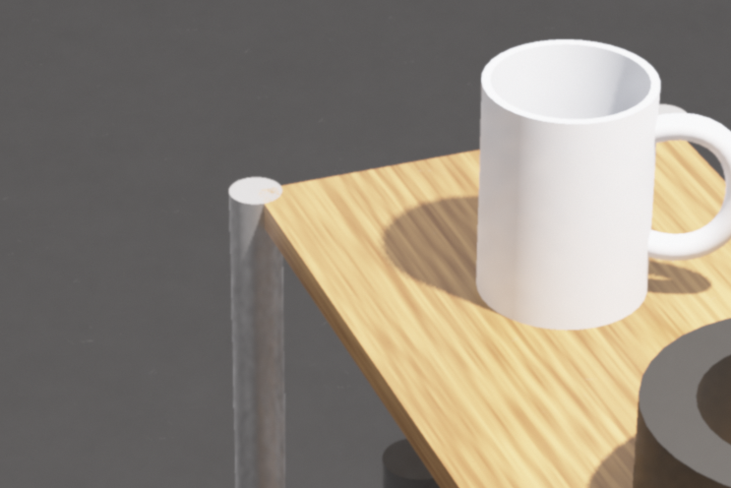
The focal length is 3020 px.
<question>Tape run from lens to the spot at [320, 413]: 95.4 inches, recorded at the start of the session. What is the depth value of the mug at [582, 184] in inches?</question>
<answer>43 inches</answer>
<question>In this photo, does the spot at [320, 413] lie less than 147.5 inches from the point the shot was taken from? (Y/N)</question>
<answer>Y</answer>
